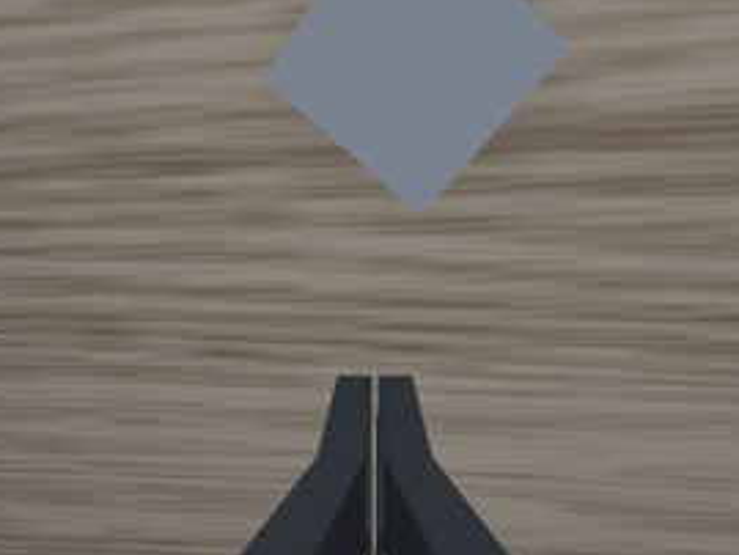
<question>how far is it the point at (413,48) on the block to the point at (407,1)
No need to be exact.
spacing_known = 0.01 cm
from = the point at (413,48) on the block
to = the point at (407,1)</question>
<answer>Roughly 0.01 m. The 0.01 cm figure must have the wrong number or unit.</answer>
